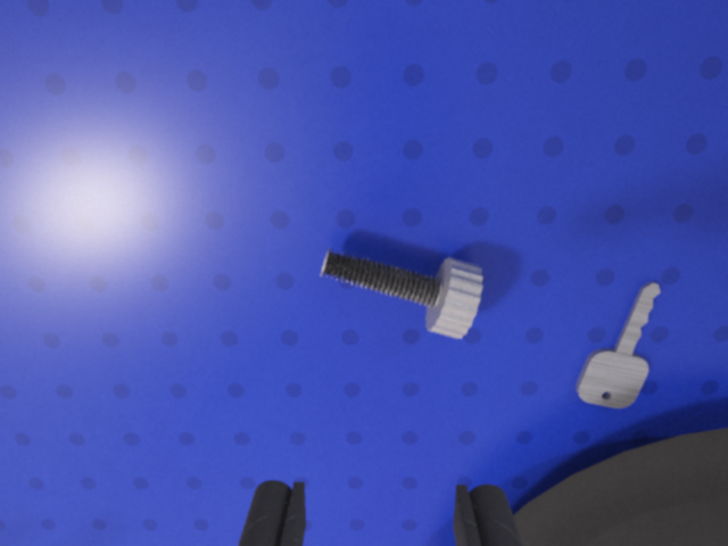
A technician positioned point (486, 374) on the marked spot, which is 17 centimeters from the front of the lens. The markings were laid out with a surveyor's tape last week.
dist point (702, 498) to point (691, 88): 14 centimeters
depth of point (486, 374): 17 centimeters
